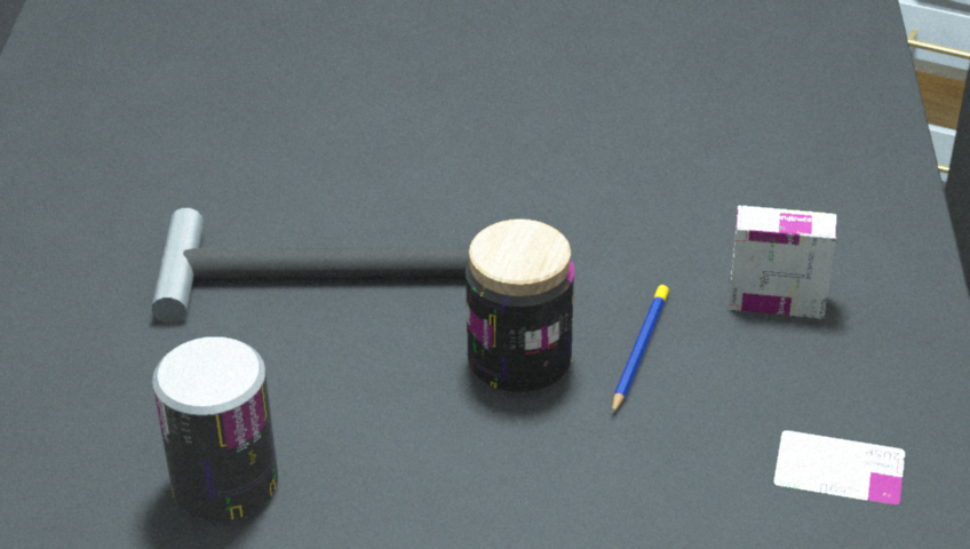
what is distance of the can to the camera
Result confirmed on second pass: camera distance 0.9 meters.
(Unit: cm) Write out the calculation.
Depth ≈ 90.0 cm, as given
No estimate is needed, so the answer is 90.0 cm.
